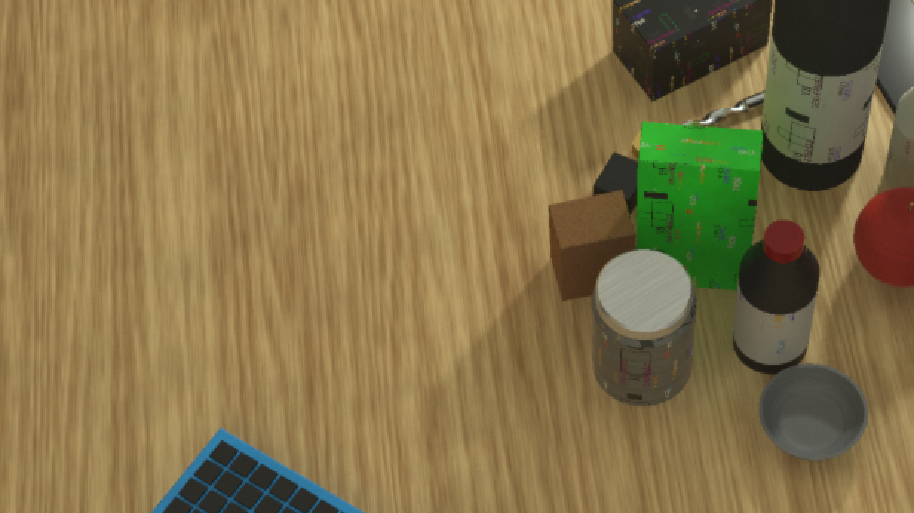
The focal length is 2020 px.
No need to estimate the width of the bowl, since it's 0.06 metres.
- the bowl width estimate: 0.06 metres
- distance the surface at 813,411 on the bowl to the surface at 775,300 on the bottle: 0.09 metres
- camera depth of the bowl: 1.17 metres
